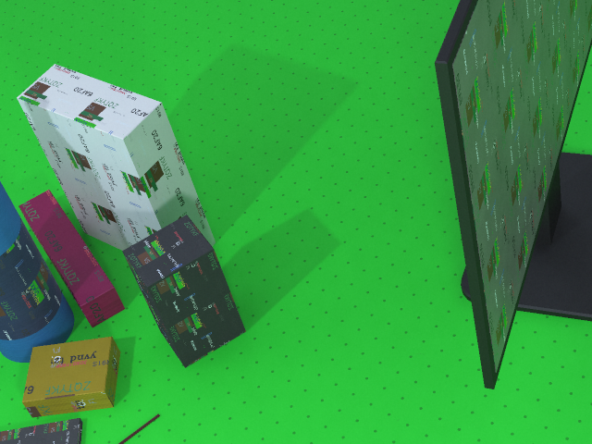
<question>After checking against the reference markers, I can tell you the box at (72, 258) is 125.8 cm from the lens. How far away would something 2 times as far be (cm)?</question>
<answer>251.6 cm.</answer>
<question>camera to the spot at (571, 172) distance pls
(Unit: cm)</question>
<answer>123 cm.</answer>
